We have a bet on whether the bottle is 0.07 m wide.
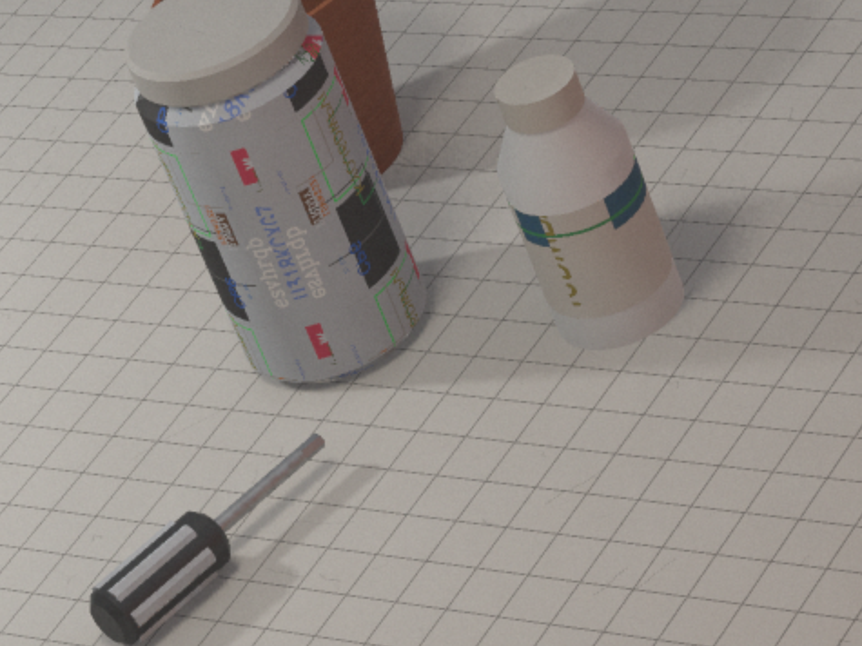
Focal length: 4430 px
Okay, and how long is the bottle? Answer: Approx. 0.11 m.
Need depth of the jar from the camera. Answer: Approx. 1.61 m.
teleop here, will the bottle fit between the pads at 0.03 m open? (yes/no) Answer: No.
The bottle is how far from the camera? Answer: Approx. 1.59 m.
